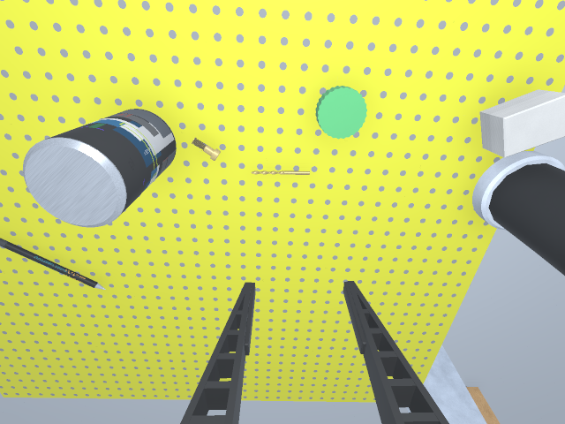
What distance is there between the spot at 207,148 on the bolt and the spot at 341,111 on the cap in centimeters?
Going straight from the spot at 207,148 on the bolt to the spot at 341,111 on the cap covers 13.8 centimetres.
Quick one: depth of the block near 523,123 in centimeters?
In camera coordinates, the block near 523,123 has a depth of 26.3 centimetres.
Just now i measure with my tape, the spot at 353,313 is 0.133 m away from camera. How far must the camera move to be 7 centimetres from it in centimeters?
Going by the figure you gave, it's 6.3 centimetres.
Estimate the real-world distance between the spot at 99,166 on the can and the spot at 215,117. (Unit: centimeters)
The segment joining the spot at 99,166 on the can and the spot at 215,117 has a length of 13.3 centimetres.
